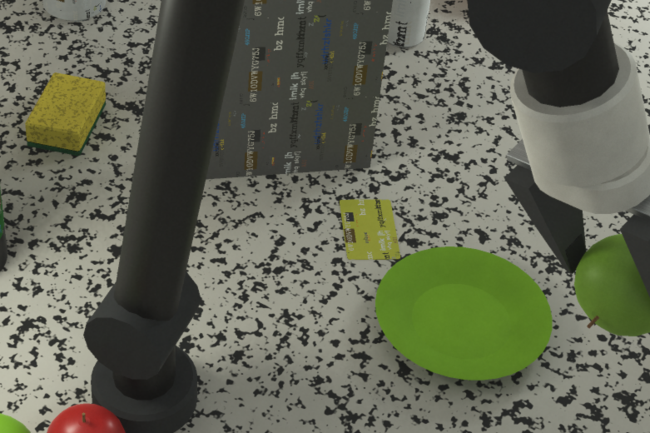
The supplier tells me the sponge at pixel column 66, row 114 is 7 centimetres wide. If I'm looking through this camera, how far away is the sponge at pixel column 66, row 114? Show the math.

Physical size = 7.0 cm (given)
Edge pixels: (38, 100), (93, 127)
Size in pixels = √((93 − 38)² + (127 − 100)²) = 61 px
Focal length ≈ 1380 px
Distance = focal length × physical size / size in pixels = 1380 × 7.0 / 61 = 158.4 cm
